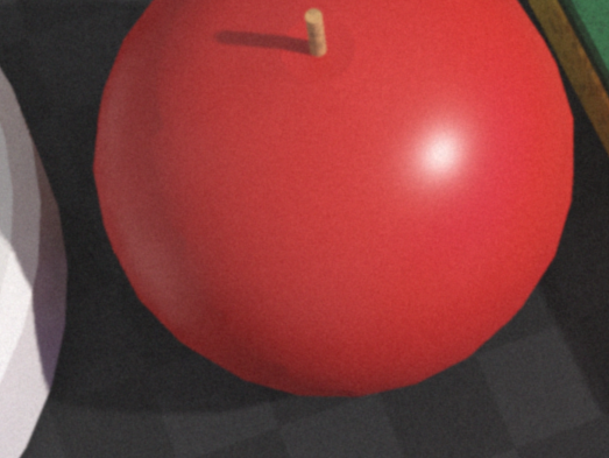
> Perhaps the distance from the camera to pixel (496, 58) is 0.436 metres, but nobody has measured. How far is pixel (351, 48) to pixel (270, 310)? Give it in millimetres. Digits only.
42
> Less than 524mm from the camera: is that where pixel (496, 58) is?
Yep
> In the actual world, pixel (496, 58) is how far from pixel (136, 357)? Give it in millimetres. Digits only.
95
